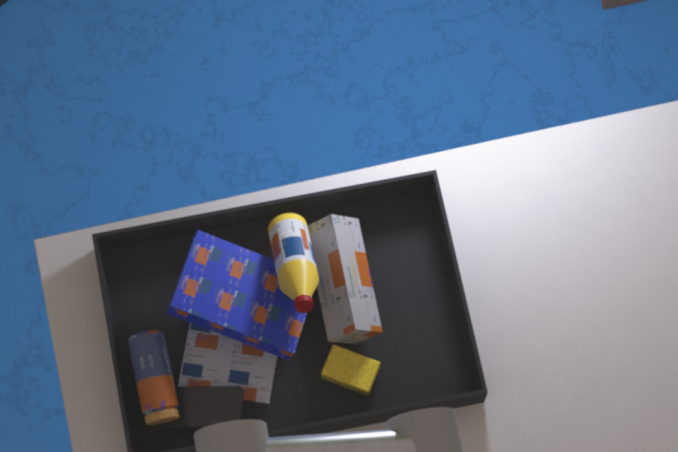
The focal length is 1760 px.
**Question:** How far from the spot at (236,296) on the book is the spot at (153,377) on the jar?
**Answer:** Estimated: 0.19 metres.

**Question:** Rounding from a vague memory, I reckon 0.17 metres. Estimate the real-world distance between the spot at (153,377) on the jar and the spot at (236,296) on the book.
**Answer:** Looks like 0.19 metres.

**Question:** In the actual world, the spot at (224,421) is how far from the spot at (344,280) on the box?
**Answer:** Straight line: 0.31 metres.

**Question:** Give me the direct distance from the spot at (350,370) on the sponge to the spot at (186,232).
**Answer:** Around 0.38 metres.

